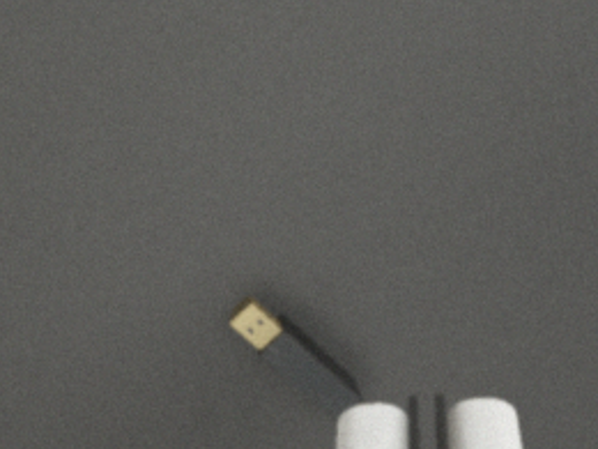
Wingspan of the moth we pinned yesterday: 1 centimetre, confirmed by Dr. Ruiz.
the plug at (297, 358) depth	21.8 centimetres
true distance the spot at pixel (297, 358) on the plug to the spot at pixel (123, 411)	5.2 centimetres
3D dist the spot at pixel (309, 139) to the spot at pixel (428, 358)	8.1 centimetres
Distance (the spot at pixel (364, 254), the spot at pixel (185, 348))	5.7 centimetres
